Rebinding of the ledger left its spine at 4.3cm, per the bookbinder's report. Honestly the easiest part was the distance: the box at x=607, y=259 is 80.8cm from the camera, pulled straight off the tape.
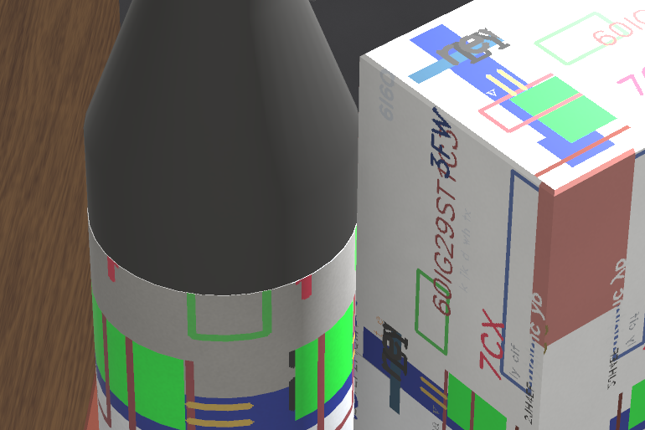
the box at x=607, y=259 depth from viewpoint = 80.8cm
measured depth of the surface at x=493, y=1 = 83.9cm
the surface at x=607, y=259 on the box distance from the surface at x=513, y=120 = 4.4cm
